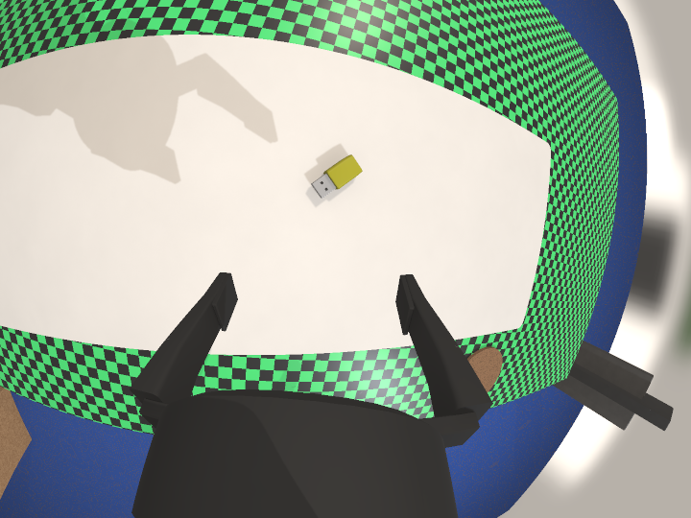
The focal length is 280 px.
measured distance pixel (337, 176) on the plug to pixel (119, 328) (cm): 19.6
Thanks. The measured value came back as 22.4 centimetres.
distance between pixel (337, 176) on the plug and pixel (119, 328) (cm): 22.4
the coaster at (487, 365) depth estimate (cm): 33.4
